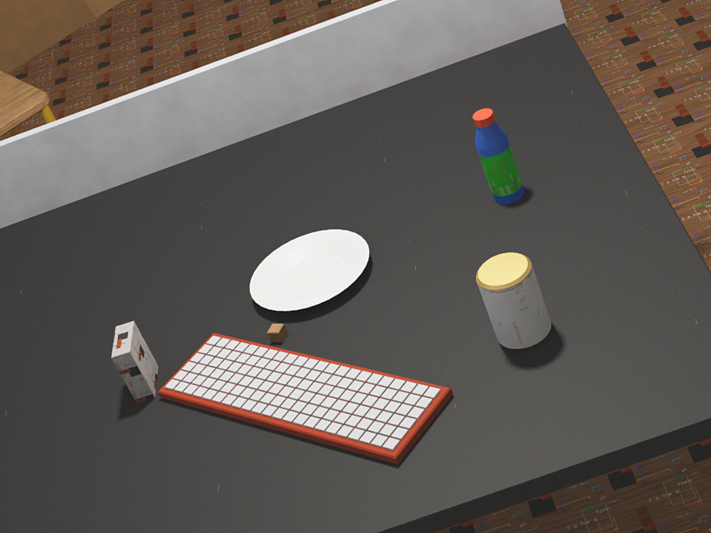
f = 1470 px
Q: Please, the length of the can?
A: 0.13 meters.
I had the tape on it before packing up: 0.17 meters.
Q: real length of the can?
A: 0.17 meters.
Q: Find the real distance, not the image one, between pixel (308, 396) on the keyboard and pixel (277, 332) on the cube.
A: 0.22 meters.
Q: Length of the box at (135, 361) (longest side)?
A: 0.16 meters.
